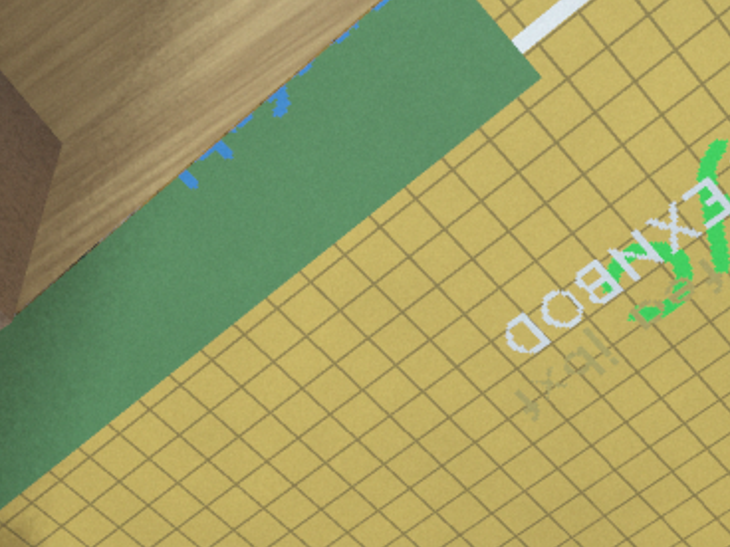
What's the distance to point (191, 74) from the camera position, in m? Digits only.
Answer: 0.23
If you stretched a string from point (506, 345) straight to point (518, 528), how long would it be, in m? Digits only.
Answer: 0.049
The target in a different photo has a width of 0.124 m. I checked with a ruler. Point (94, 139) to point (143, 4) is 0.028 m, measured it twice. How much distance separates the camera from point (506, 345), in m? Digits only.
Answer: 0.264
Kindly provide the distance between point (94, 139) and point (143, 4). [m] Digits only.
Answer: 0.028
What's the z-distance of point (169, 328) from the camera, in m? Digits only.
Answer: 0.253
